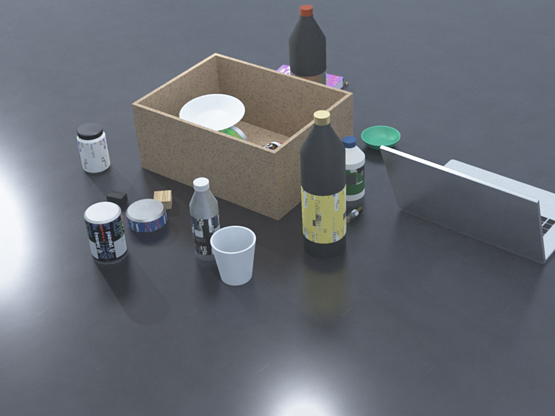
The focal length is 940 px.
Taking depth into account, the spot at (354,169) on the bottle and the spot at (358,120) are 0.36 metres apart.
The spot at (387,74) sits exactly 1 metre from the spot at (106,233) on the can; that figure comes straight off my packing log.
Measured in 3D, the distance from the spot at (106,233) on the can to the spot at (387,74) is 1 metre.
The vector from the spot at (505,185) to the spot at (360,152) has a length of 0.33 metres.
